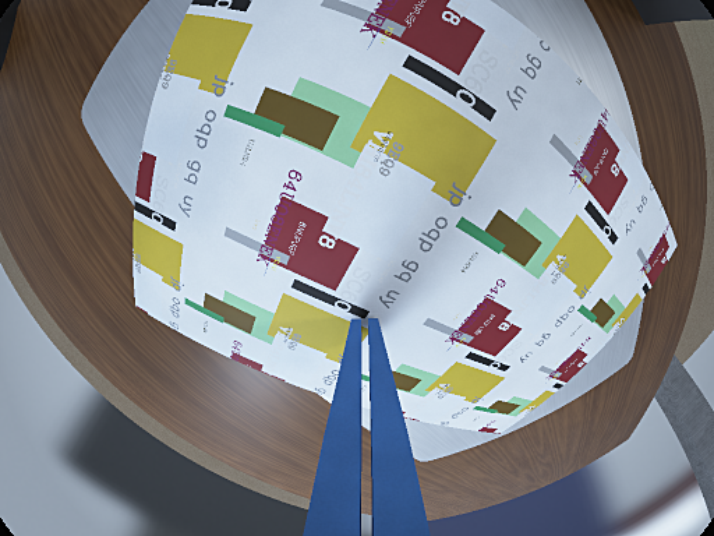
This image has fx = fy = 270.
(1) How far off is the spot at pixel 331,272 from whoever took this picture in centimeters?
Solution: 11.1 cm
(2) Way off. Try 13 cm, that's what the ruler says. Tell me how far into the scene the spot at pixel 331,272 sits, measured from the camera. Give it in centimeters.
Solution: 13 cm
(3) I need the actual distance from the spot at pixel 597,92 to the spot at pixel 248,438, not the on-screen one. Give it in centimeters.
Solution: 39.8 cm
